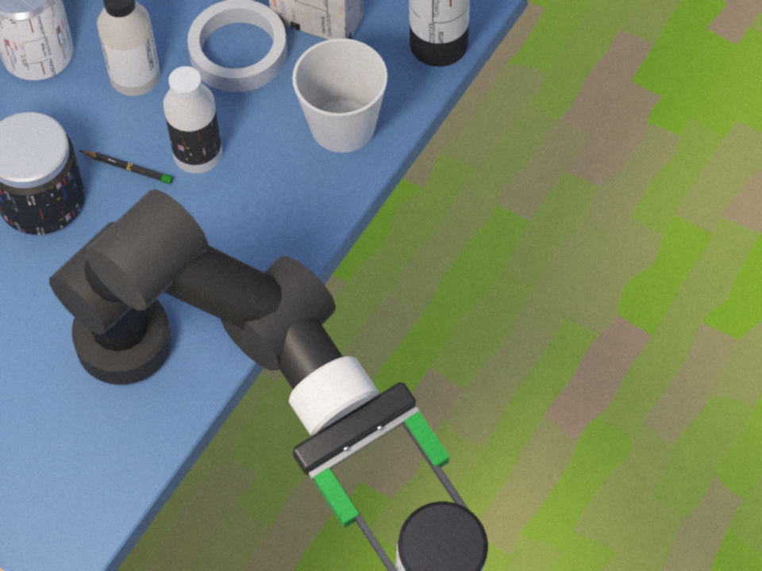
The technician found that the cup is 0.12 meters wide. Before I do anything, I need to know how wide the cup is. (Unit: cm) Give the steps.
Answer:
Actual size ≈ 12.0 cm (as stated)
Answer: 12.0 cm
